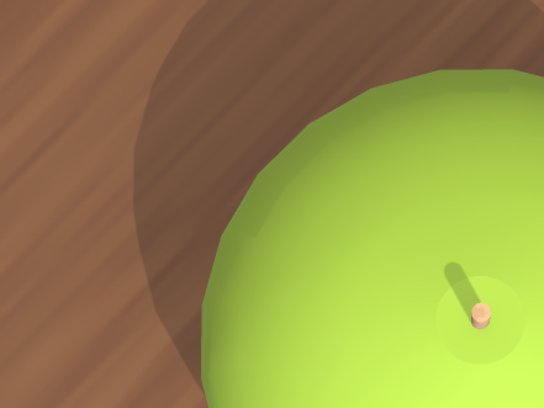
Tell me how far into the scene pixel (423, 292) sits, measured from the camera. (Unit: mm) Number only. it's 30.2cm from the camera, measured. 302
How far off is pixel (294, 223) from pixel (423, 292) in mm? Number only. 23
